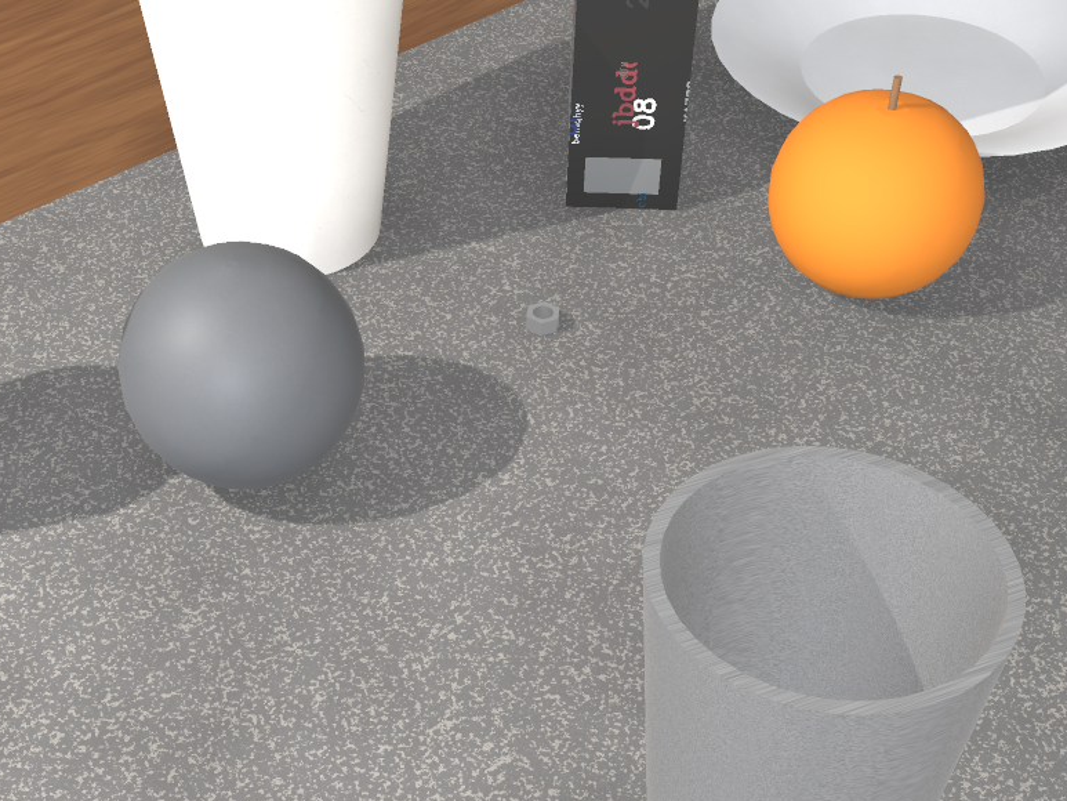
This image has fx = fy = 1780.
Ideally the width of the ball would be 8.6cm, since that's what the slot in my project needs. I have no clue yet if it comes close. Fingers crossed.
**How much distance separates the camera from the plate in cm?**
65cm

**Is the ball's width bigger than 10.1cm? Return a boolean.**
False

